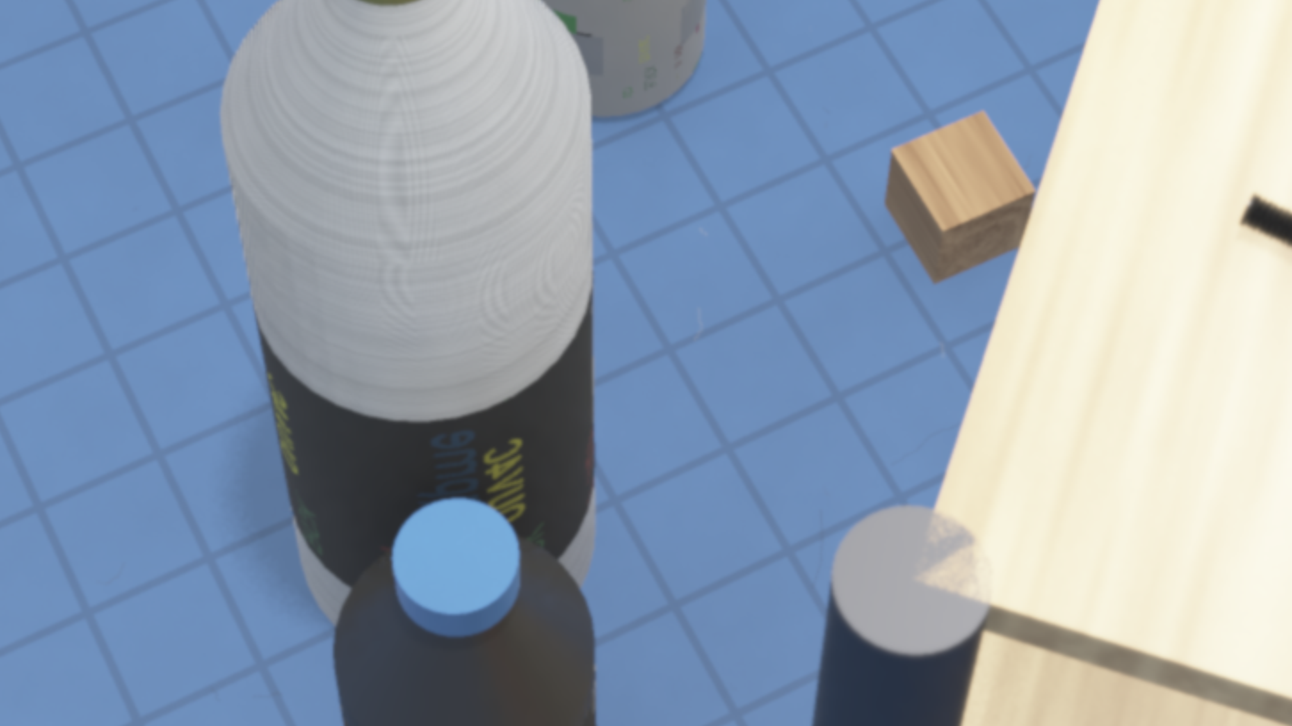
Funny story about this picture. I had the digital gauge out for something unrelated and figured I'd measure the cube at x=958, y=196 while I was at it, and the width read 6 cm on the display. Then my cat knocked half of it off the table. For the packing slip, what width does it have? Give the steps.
True size = 6.0 cm (as stated)
Answer: 6.0 cm
